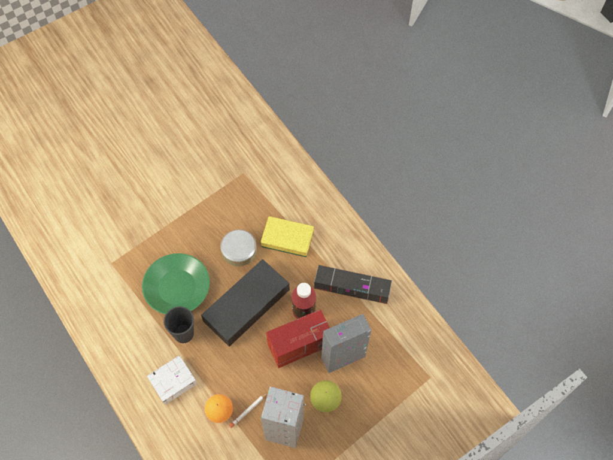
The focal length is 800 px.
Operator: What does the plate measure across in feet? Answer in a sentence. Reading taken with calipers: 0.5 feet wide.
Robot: The physical width of the plate comes out to 0.5 feet.
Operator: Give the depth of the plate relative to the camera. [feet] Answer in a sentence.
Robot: The depth of the plate is 6 feet.
